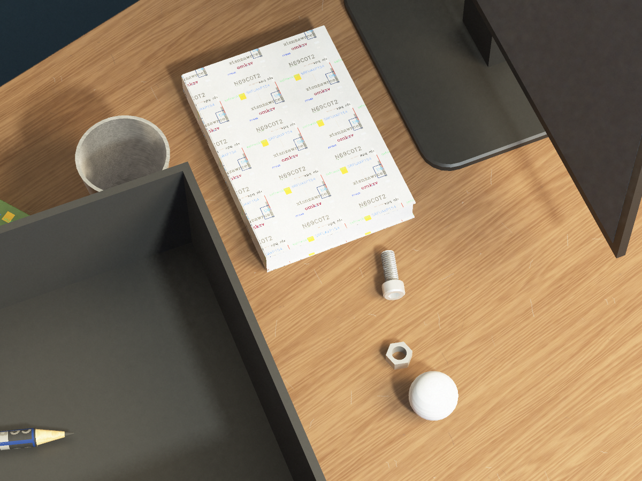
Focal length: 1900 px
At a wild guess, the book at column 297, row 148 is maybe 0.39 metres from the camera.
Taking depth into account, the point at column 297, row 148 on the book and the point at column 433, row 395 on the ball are 0.26 metres apart.
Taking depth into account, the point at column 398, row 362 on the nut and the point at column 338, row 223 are 0.13 metres apart.
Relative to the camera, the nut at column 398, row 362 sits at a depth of 1.55 metres.
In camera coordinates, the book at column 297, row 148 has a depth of 1.63 metres.
